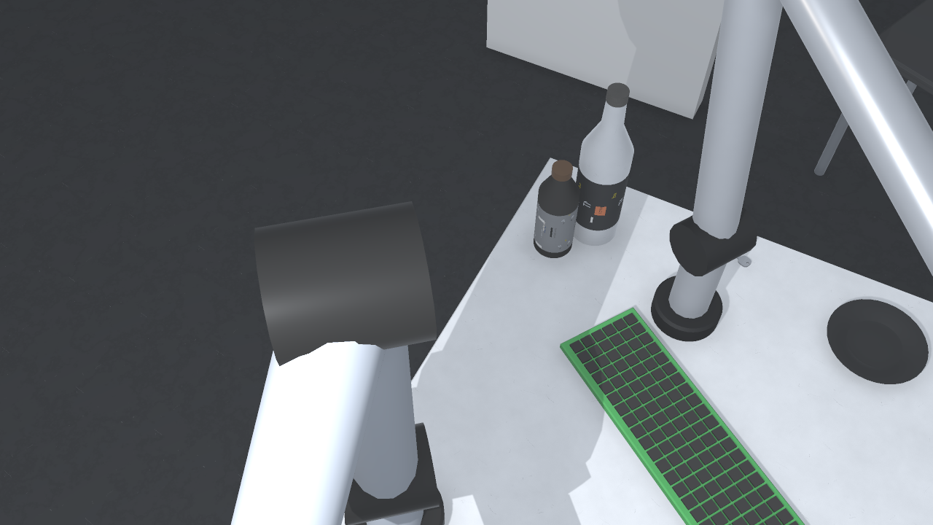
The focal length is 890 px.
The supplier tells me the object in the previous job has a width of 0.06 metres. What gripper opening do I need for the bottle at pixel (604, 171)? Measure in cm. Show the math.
Distance from the camera ≈ 128.2 cm
Endpoints: (580, 158), (629, 169)
Apparent size = √((629 - 580)² + (169 - 158)²) = 50 px
Real size = distance from the camera · apparent size / focal length = 128.2 · 50 / 890 = 7.2 cm
